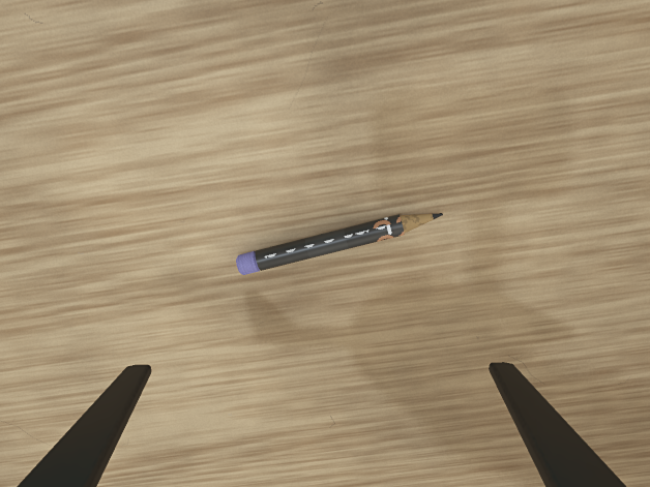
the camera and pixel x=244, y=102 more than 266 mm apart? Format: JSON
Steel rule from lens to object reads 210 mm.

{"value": false}

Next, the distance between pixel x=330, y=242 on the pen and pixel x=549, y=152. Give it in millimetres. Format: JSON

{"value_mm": 110}

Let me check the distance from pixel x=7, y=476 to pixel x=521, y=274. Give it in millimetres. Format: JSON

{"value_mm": 344}

